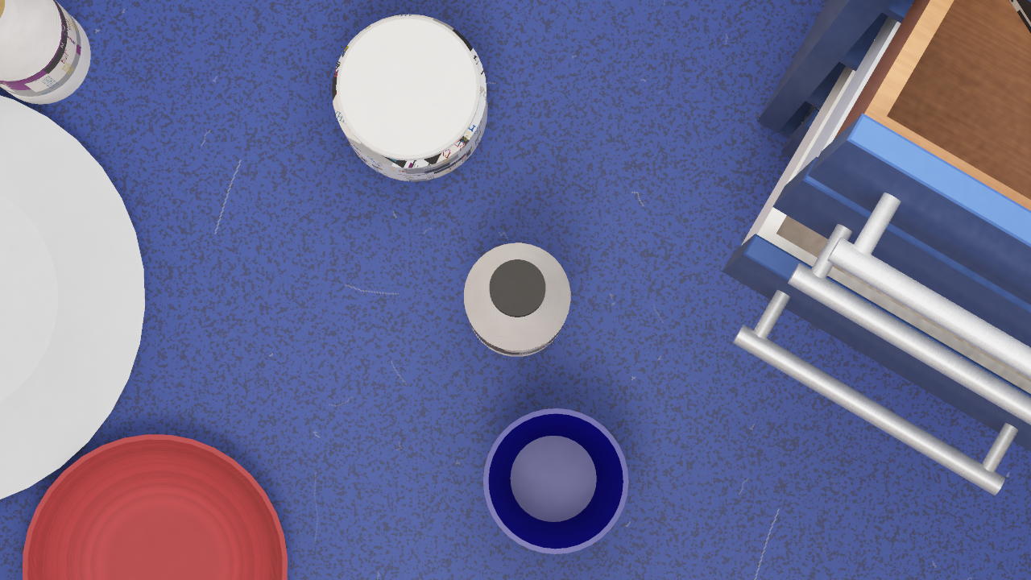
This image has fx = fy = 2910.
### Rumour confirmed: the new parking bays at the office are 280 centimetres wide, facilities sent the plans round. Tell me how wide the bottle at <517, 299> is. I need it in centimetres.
6 centimetres

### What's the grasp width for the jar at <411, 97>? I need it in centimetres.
9 centimetres

